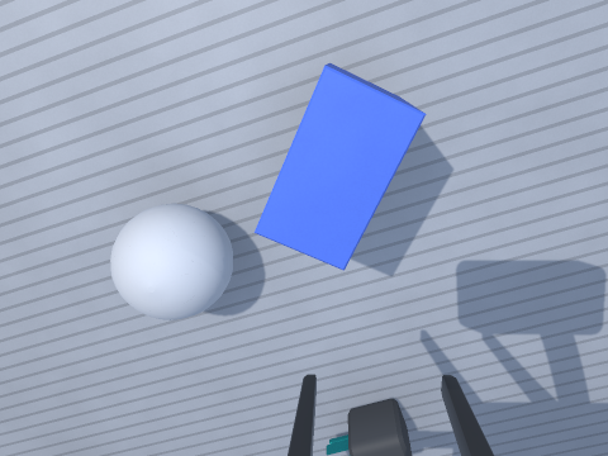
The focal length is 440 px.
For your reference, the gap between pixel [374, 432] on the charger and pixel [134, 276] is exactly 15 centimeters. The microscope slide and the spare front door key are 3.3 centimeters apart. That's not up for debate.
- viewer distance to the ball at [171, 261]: 17.7 centimeters.
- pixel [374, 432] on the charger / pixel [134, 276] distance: 15 centimeters.
